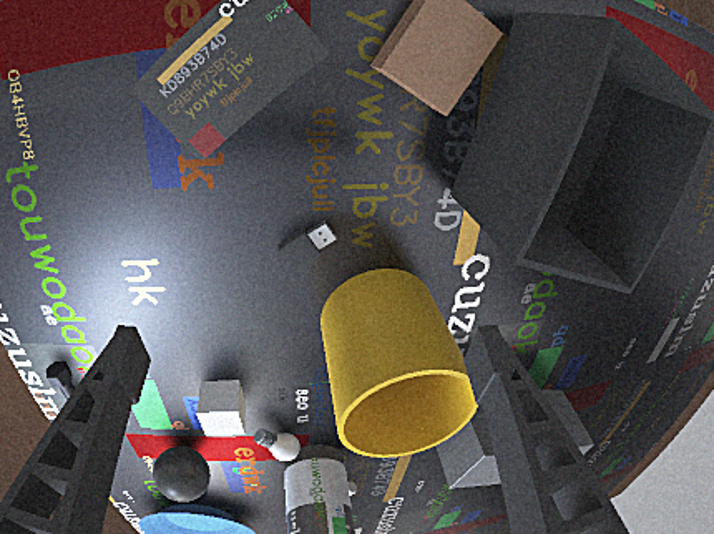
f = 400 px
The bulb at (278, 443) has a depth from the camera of 308 millimetres.
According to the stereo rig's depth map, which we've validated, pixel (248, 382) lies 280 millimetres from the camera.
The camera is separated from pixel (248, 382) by 280 millimetres.
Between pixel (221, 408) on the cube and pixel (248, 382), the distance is 32 millimetres.
